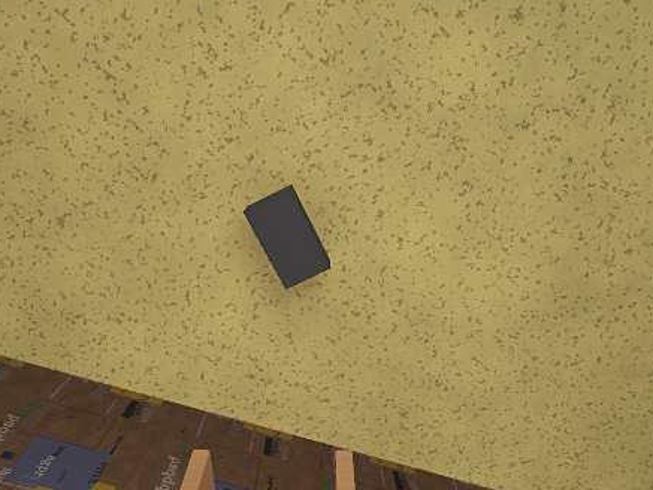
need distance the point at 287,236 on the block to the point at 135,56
As the crow flies, the point at 287,236 on the block to the point at 135,56 is 14.2cm.
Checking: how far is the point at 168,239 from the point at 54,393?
From the point at 168,239 to the point at 54,393 it is 67.5cm.
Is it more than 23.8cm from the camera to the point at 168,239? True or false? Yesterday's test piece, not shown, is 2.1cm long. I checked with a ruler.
True.
